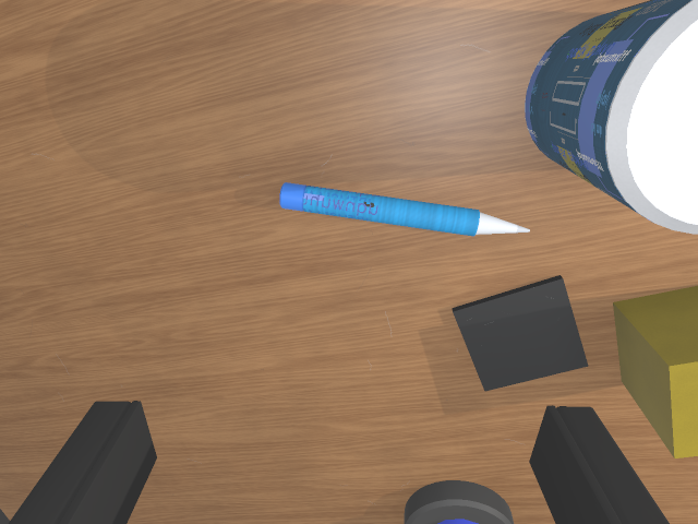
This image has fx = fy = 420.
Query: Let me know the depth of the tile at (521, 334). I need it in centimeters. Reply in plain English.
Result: It's 27.5 cm away.
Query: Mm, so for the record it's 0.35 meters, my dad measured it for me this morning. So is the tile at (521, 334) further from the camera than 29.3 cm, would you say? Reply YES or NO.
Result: YES.
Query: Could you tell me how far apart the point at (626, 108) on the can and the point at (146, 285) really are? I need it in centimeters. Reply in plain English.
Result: 37.9 cm
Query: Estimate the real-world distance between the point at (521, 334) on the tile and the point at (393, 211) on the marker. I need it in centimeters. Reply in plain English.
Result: Straight line: 15.4 cm.
